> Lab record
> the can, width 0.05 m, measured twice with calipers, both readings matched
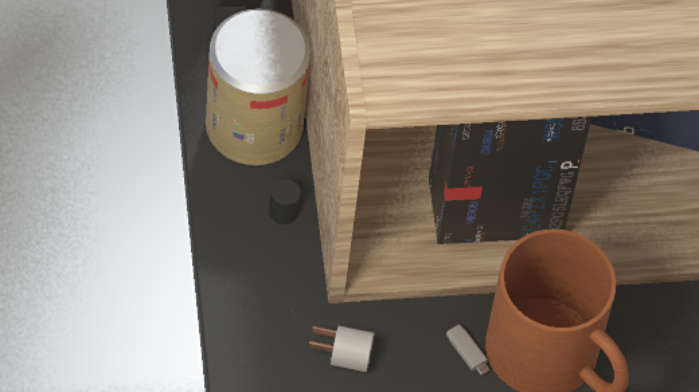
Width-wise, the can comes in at 0.05 m.
